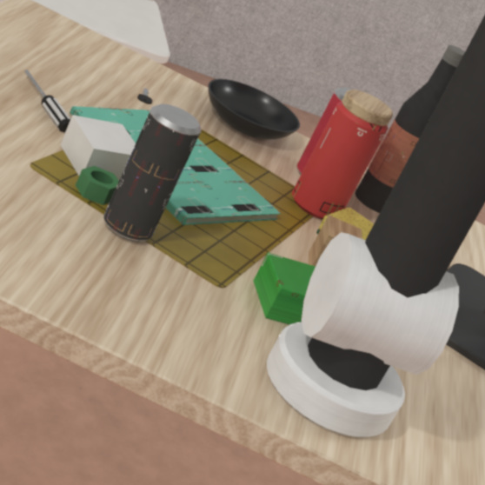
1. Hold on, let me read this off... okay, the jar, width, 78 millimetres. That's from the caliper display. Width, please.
78 millimetres
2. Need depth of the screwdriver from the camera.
approximately 1525 millimetres
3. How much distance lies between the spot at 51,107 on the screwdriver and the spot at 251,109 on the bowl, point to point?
approximately 437 millimetres
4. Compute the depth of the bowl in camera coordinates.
approximately 1872 millimetres
